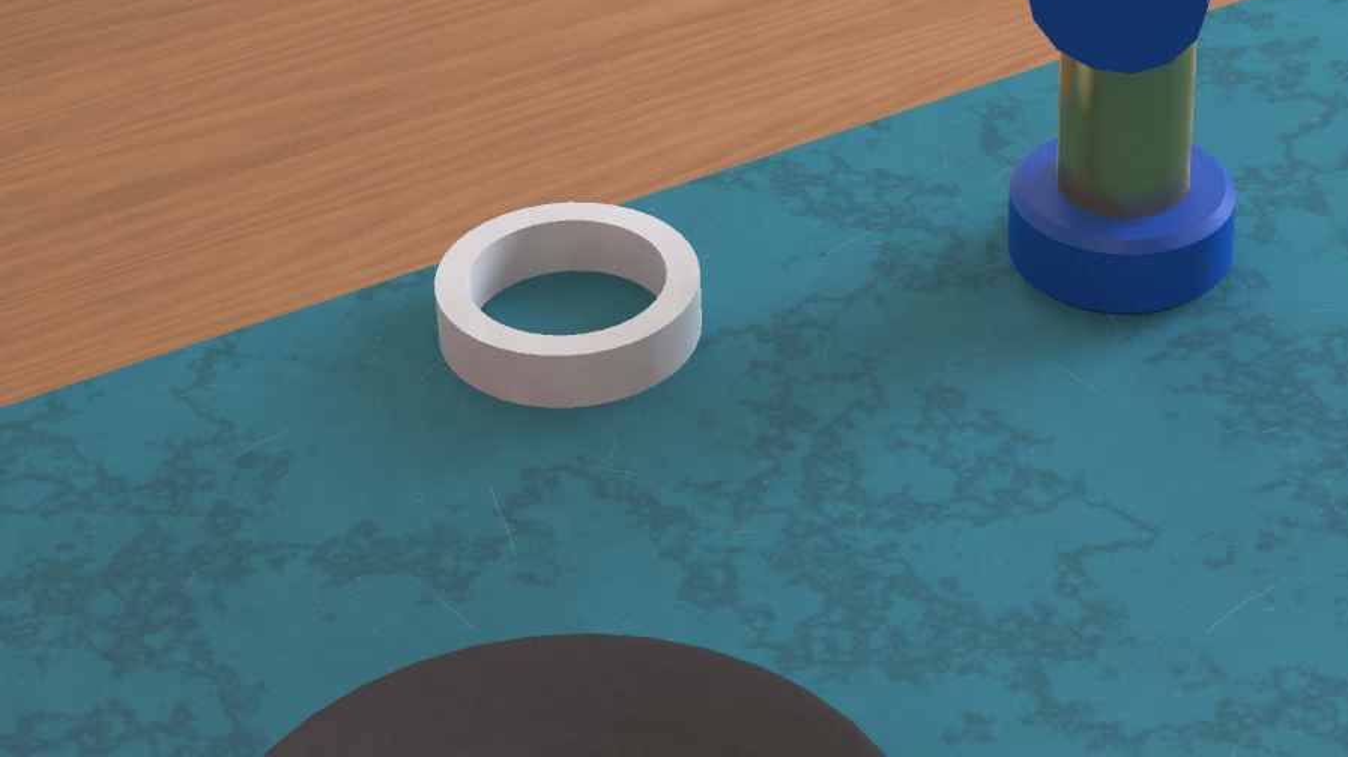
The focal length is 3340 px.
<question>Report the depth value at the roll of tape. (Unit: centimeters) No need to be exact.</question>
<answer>123cm</answer>
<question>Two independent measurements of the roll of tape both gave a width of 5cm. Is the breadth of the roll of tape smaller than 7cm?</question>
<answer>yes</answer>
